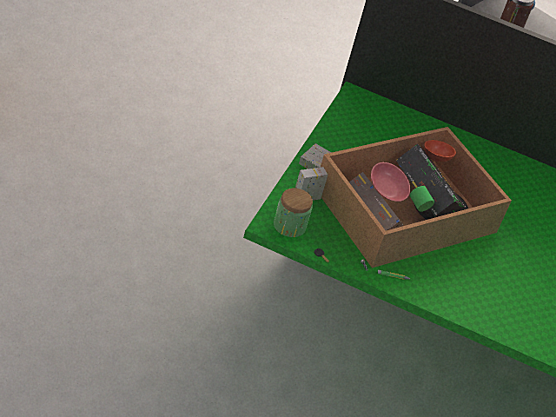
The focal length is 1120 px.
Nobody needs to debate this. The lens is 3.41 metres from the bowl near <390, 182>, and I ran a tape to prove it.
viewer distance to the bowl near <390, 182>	3.41 metres
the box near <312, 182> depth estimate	3.37 metres
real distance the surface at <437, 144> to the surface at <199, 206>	1.34 metres
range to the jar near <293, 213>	3.24 metres
